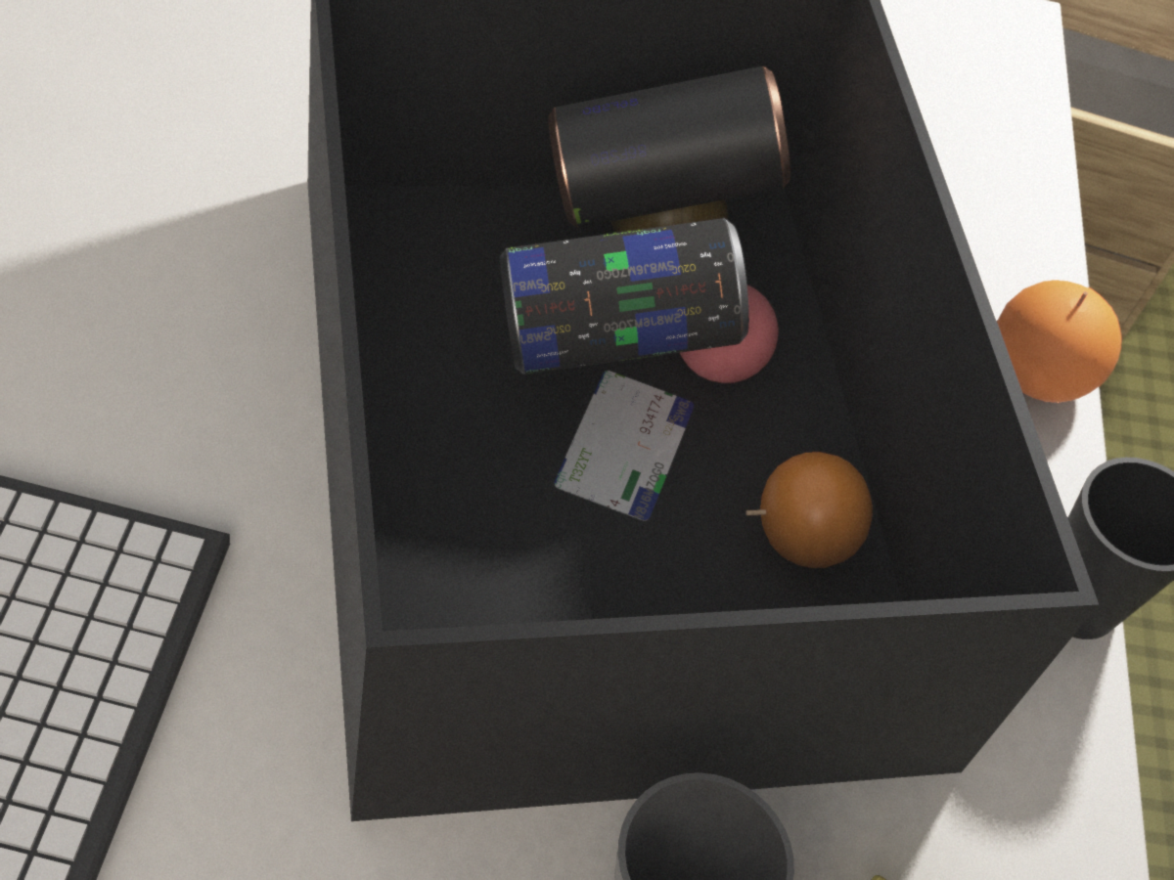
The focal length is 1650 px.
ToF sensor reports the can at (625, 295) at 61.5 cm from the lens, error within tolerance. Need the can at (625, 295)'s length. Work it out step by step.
Depth = 61.5 cm (as stated)
Endpoints: (506, 312), (745, 279)
Apparent size = √((745 - 506)² + (312 - 279)²) = 241 px
Actual size = depth × apparent size / focal length = 61.5 × 241 / 1650 = 9.0 cm
